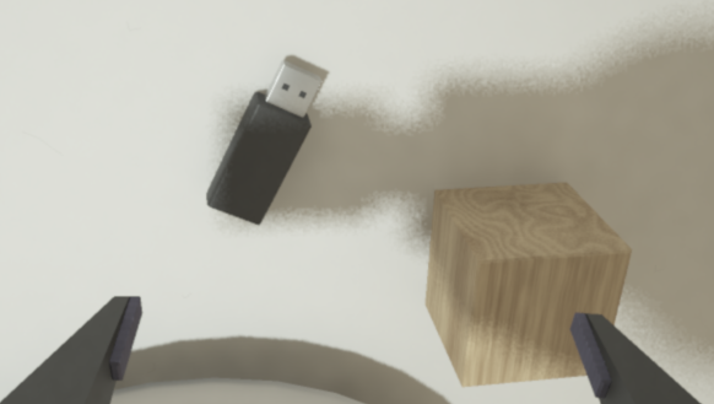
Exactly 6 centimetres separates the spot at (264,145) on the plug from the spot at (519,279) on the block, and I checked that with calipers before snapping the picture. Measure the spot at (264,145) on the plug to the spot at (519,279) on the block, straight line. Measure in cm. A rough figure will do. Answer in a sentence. It comes to 6 centimetres.
